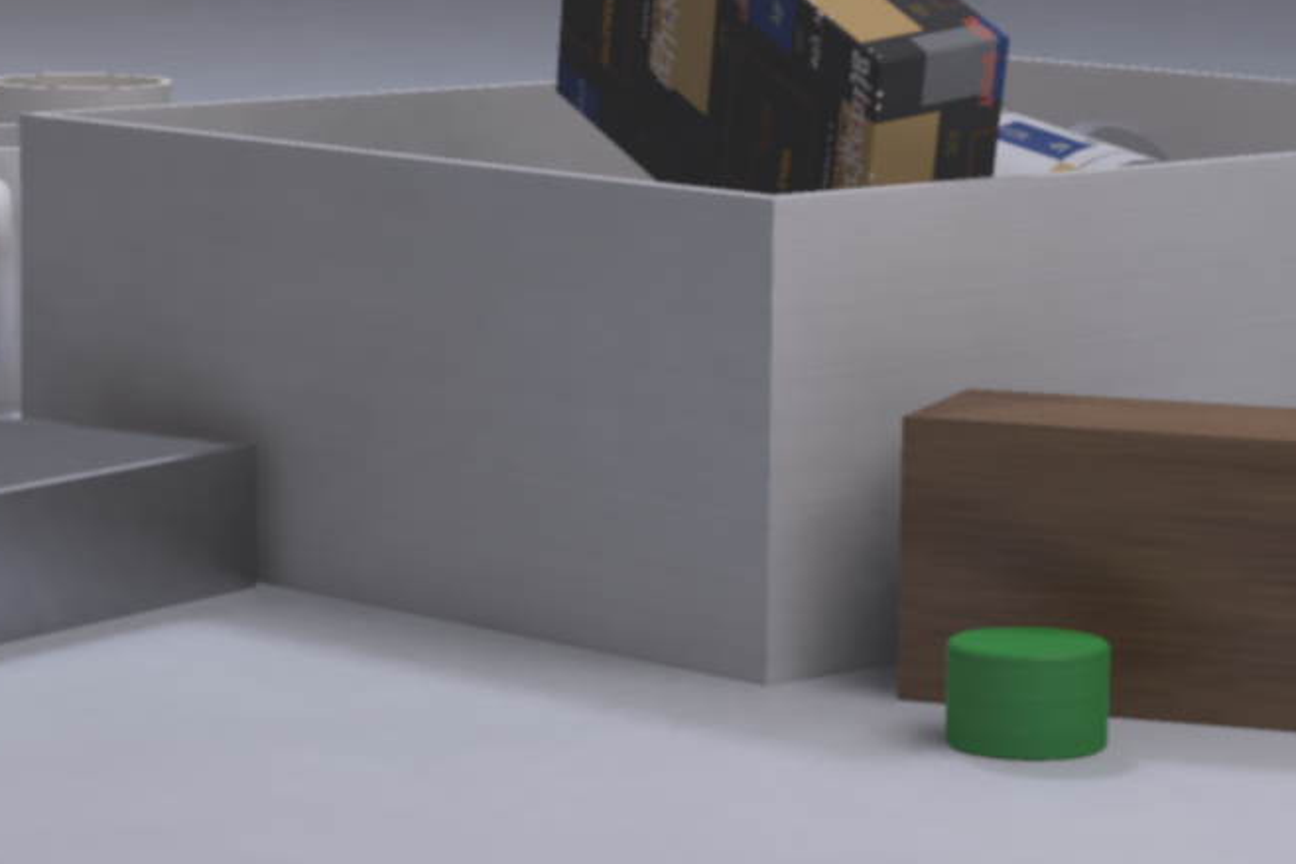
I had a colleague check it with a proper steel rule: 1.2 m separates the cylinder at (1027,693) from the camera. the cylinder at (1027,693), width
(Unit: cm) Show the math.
Distance from the camera = 120.0 cm (your figure)
Edge pixels: (946, 694), (1107, 694)
Apparent span = 1107 - 946 = 161 px
Focal length ~ 5370 px
Physical span = distance from the camera * apparent span / focal length = 120.0 * 161 / 5370 = 3.6 cm
